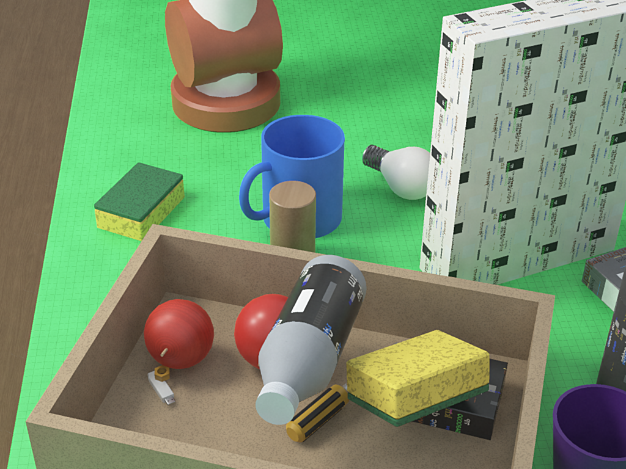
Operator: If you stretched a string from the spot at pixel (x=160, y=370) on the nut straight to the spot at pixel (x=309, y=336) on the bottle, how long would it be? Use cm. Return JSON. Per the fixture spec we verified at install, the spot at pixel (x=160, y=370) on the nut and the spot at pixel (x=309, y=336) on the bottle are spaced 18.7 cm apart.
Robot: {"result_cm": 18.7}
